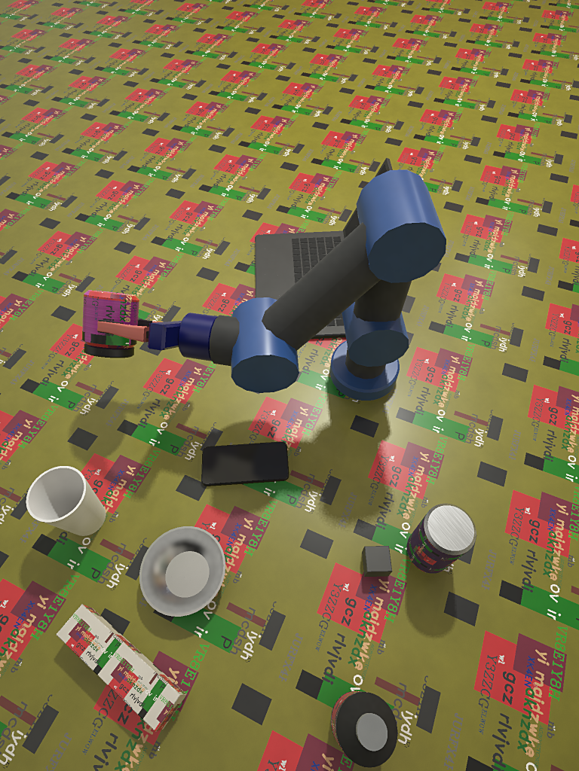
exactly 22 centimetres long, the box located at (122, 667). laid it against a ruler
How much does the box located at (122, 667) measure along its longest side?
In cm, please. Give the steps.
Physical span ~ 22.0 cm (your figure)
So the length is 22.0 cm.
